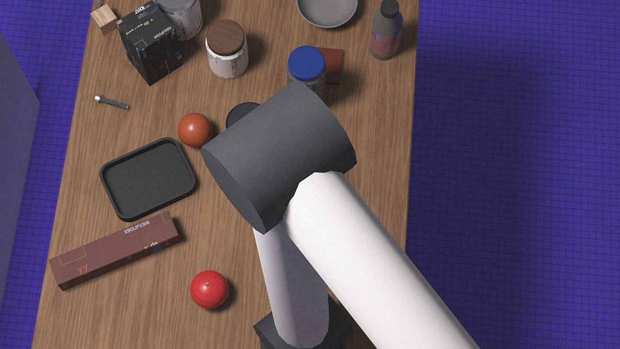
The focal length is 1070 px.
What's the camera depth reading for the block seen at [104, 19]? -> 1.82 m
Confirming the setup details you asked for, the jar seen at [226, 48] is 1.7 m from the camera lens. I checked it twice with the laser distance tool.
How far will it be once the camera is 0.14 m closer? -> 1.56 m
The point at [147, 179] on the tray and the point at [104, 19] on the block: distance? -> 0.29 m
